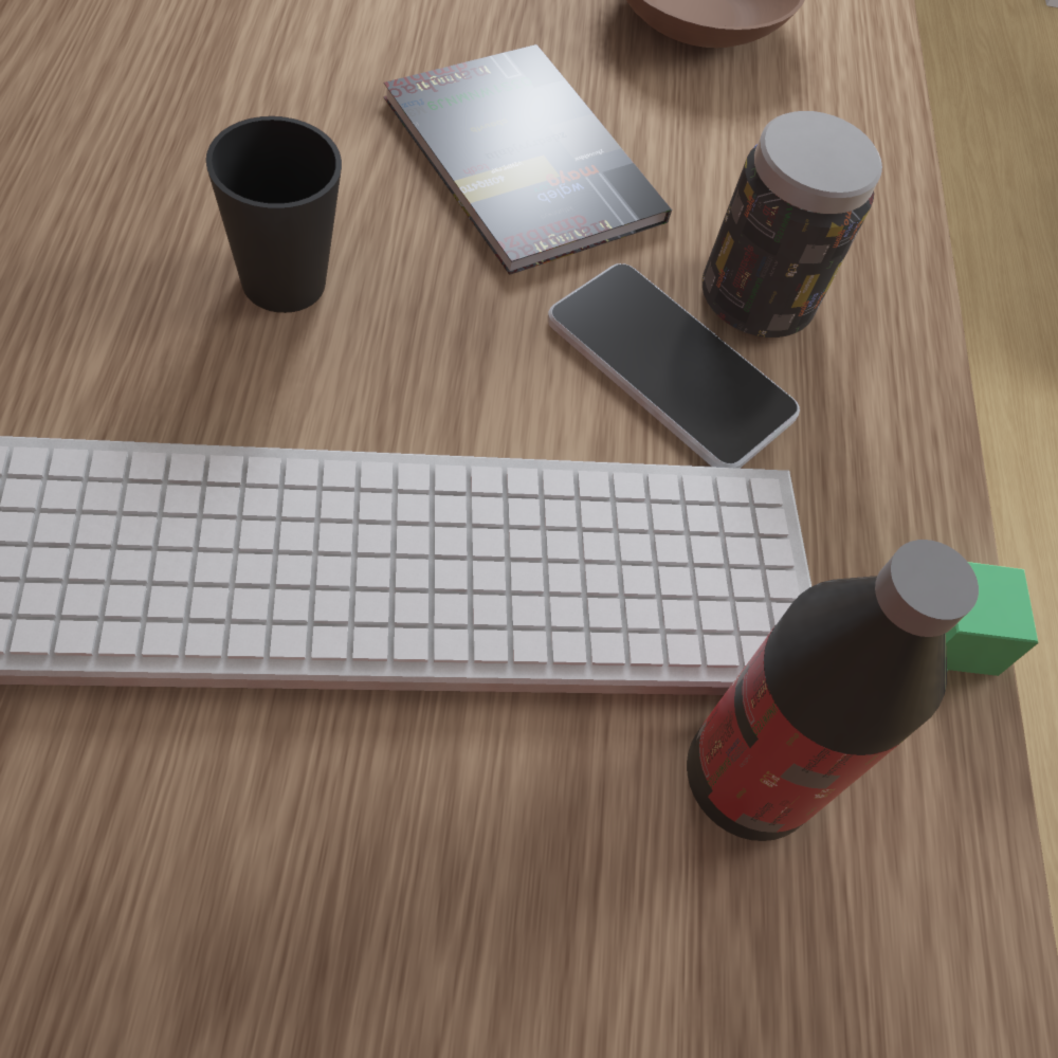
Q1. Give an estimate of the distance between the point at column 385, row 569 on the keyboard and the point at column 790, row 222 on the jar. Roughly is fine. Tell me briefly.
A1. Straight line: 0.29 m.

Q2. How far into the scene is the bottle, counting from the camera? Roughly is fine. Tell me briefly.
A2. 0.4 m from the camera.

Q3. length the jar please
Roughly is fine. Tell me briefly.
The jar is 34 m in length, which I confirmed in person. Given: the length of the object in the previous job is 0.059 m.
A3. It looks closer to 0.13 m, so I'd double-check that 34 m.

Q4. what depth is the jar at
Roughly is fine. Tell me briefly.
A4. It's about 0.6 m away.

